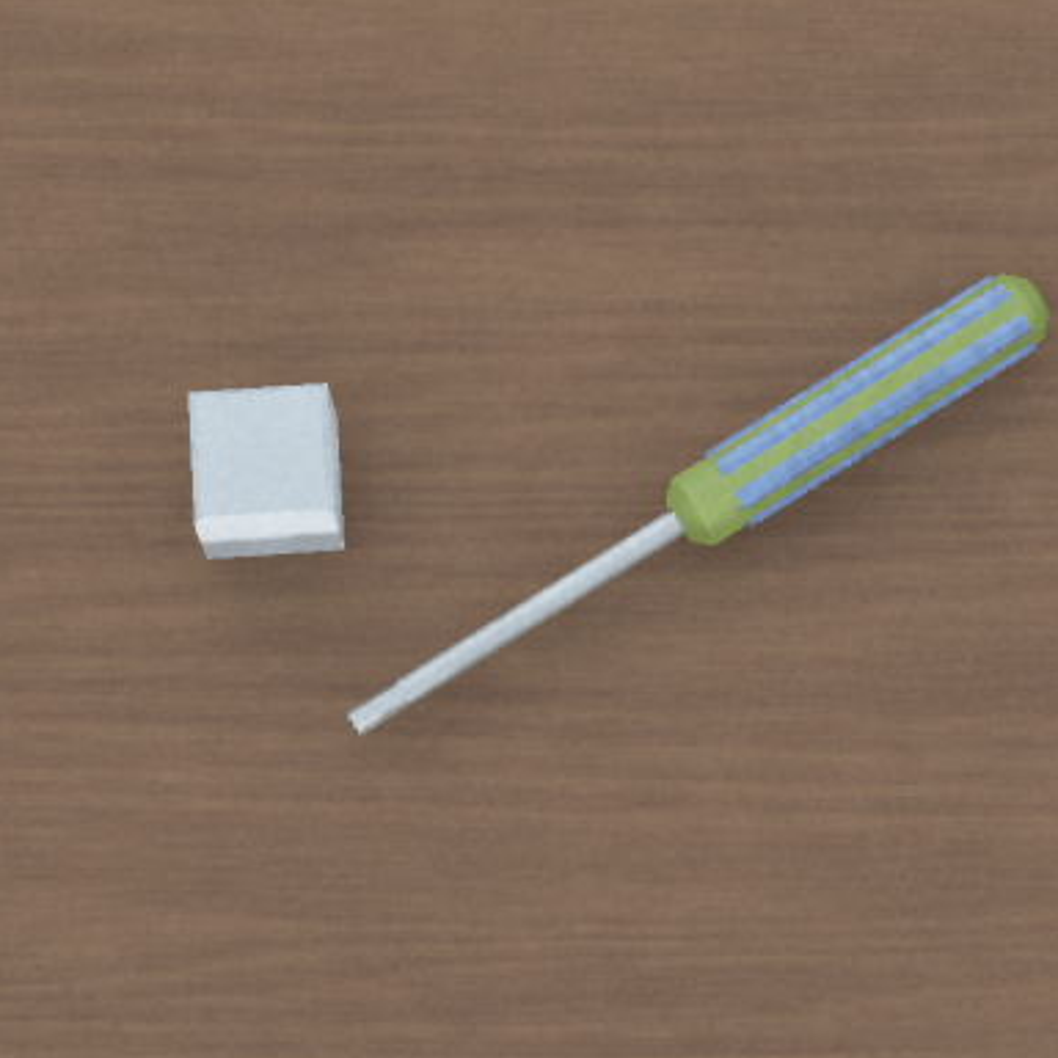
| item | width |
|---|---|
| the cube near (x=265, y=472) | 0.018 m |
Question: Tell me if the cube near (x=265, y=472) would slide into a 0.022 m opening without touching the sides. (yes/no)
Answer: Yes

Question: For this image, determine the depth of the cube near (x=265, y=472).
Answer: Depth: 0.842 m.

